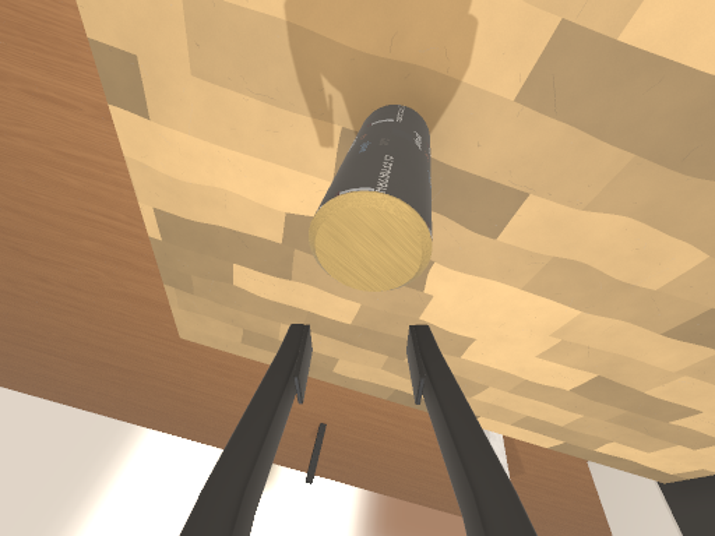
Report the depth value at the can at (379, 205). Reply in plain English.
The can at (379, 205) sits 106 millimeters from the camera.
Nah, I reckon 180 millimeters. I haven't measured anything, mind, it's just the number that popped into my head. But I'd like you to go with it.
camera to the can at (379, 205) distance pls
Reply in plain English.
Seen from the camera, the can at (379, 205) lies at a depth of 106 millimeters.
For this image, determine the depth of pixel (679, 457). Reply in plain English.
The distance from the camera to pixel (679, 457) is 465 millimeters.
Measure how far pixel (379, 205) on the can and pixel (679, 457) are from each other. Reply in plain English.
Straight-line distance, pixel (379, 205) on the can to pixel (679, 457): 700 millimeters.
